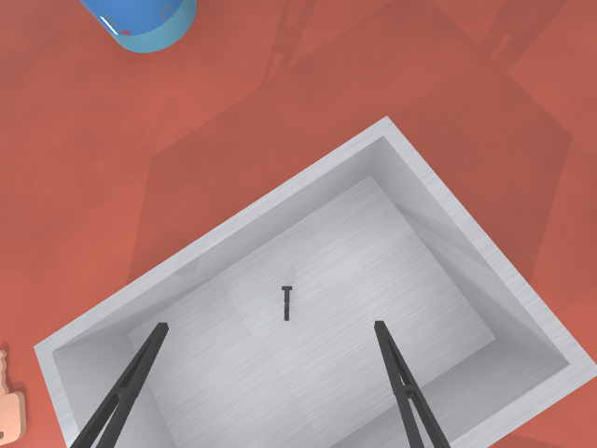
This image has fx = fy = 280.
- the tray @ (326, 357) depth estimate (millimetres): 147
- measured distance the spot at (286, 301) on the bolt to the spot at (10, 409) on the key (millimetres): 174
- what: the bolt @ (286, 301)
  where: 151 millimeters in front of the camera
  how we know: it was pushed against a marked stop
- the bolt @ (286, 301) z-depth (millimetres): 151
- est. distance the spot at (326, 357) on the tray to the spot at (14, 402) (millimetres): 184
